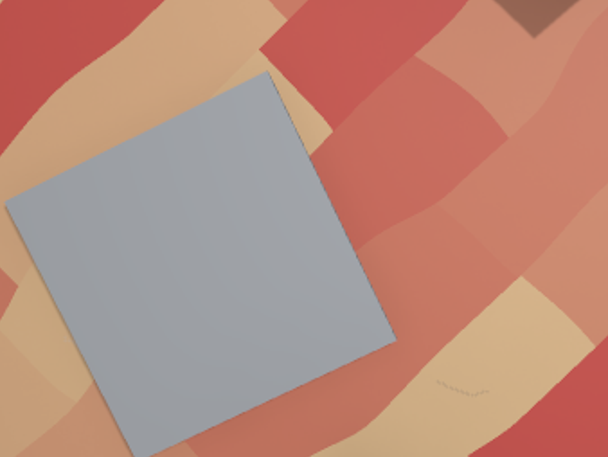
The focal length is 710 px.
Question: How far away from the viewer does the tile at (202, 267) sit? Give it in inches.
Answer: Estimated at 5.3 inches.

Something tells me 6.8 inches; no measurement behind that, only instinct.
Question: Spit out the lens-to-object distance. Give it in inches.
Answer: Around 5.3 inches.

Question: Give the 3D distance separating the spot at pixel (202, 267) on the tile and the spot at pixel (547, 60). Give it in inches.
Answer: roughly 2.9 inches

